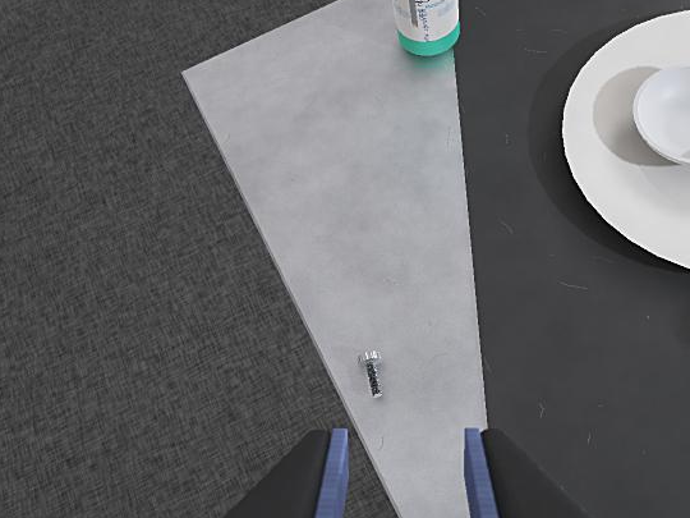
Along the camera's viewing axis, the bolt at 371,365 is 43 cm out.
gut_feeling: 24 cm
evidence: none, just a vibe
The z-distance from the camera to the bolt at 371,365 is 43 cm.
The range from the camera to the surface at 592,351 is 42 cm.
